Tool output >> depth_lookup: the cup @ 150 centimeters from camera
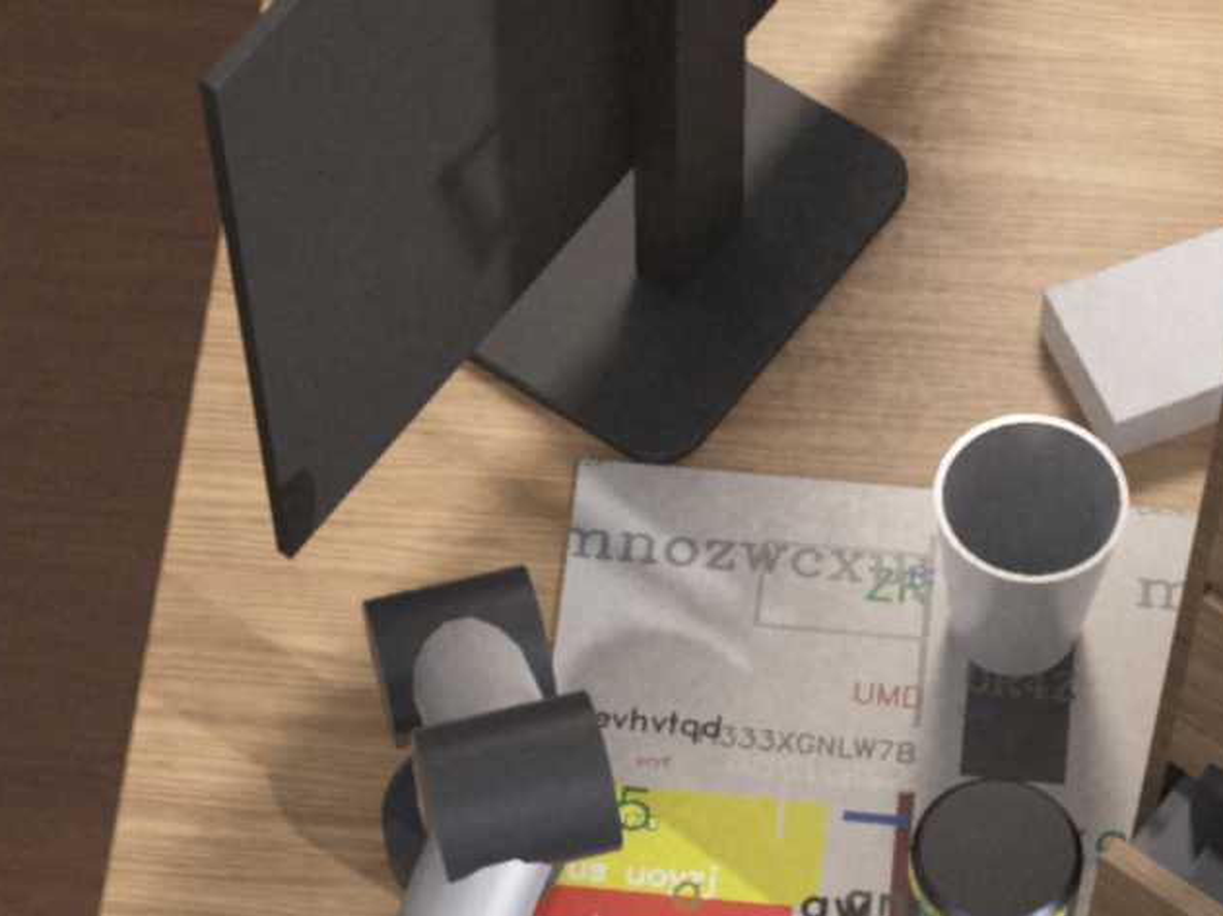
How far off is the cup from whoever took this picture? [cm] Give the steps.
Distance from the camera = 150.0 cm, as given
There's nothing to calculate: the depth is 150.0 cm.
